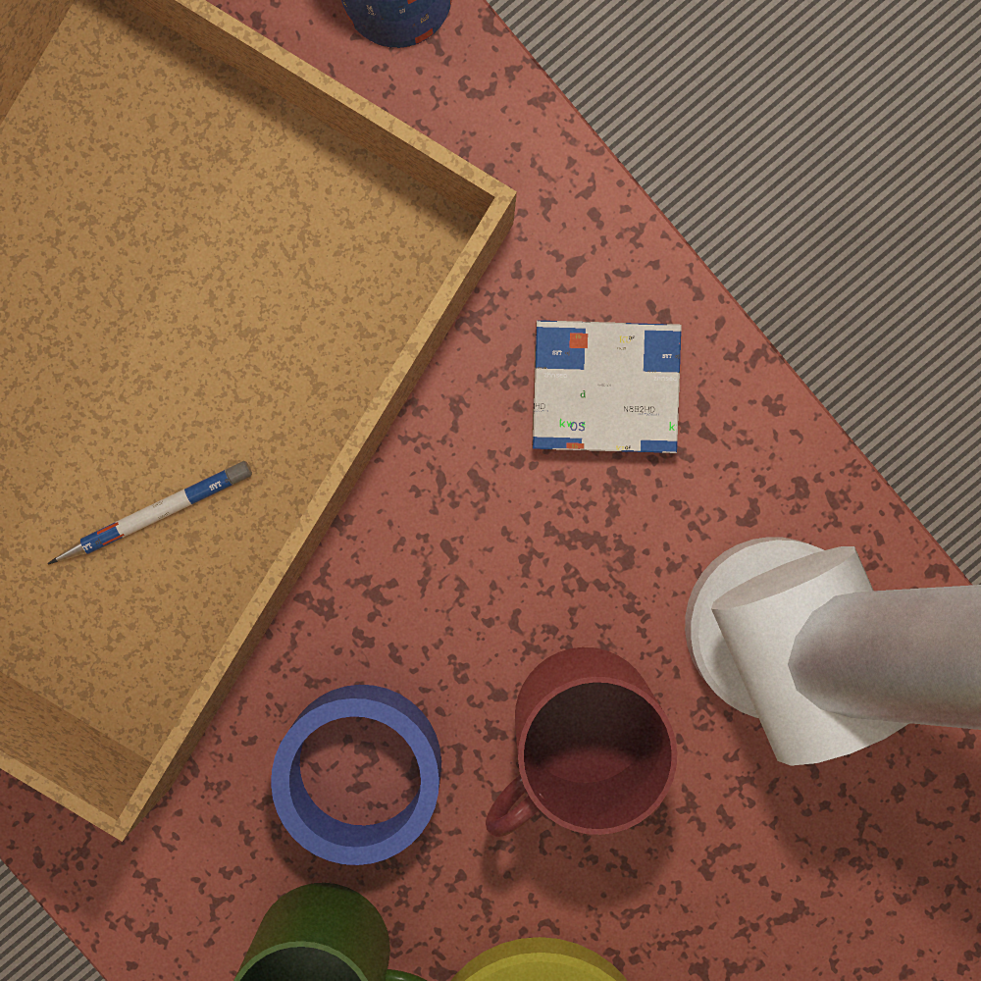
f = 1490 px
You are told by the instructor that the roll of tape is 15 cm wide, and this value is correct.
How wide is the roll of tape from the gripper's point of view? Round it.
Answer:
15 cm
